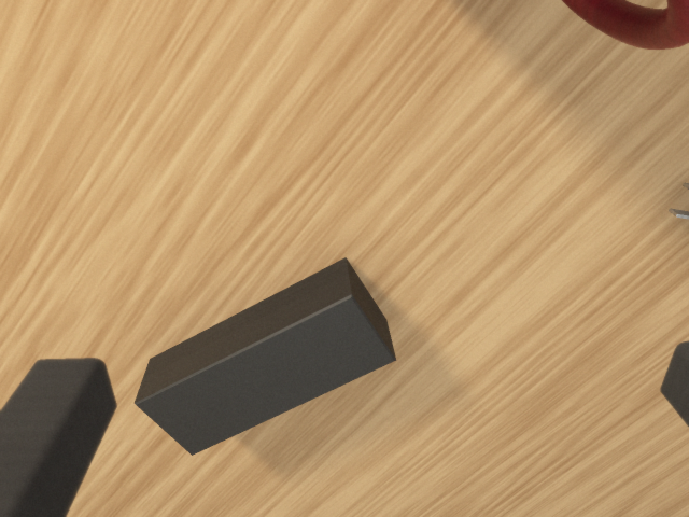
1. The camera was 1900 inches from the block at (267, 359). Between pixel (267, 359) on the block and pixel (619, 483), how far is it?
10.6 inches.
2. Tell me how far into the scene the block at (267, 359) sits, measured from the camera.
1900 inches can't be right. It looks like about 9.3 inches.
